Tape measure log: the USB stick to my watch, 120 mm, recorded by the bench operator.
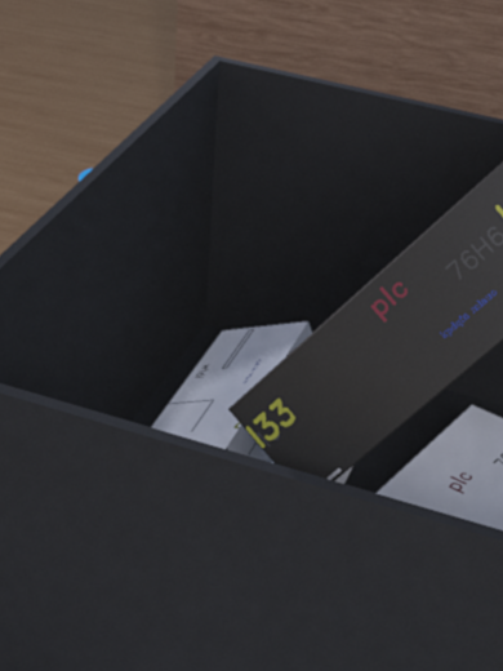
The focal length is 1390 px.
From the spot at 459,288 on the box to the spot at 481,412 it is 318 mm.
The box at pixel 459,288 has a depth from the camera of 604 mm.
